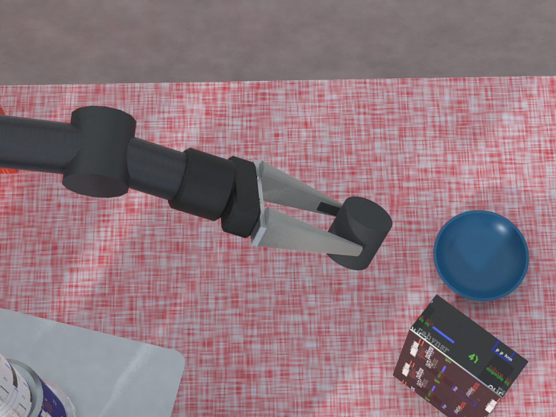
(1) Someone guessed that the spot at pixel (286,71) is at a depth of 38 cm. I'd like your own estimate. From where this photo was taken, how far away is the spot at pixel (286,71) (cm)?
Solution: 162.4 cm.
